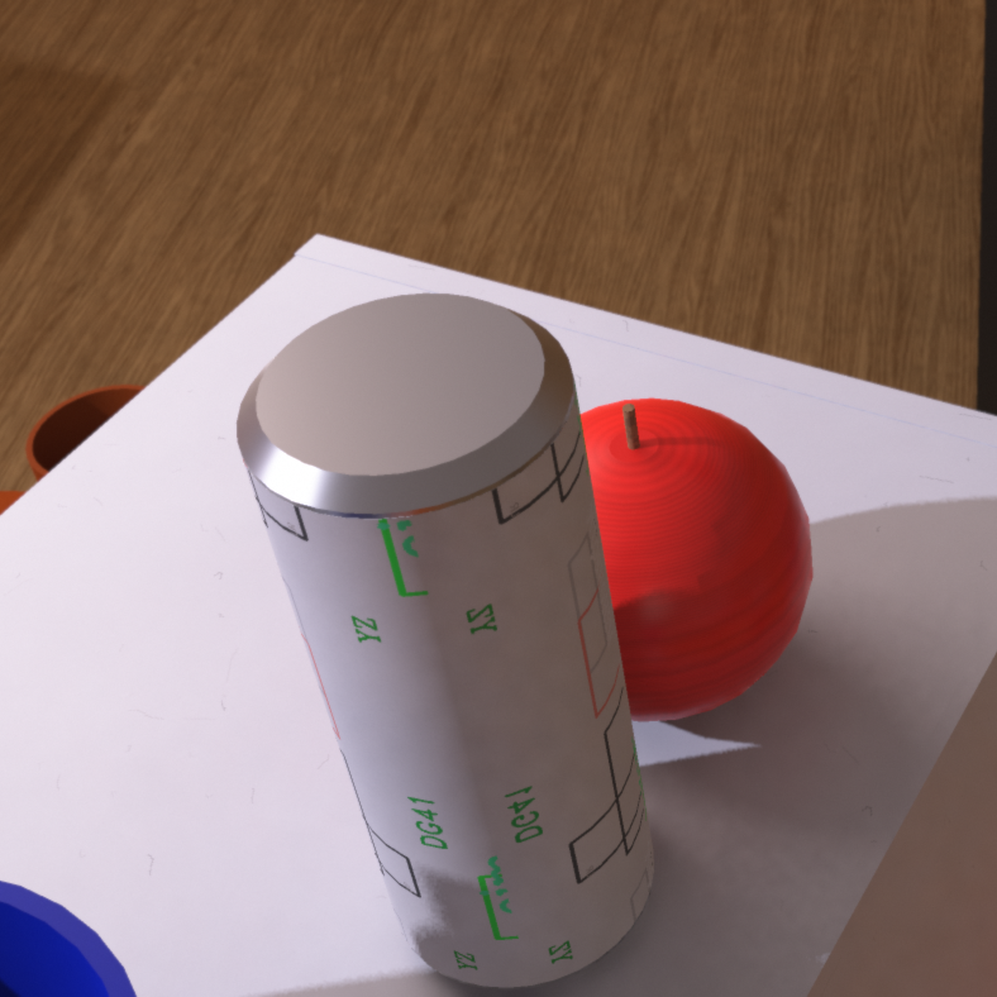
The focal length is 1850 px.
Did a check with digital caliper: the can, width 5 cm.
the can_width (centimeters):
5
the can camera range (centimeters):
29
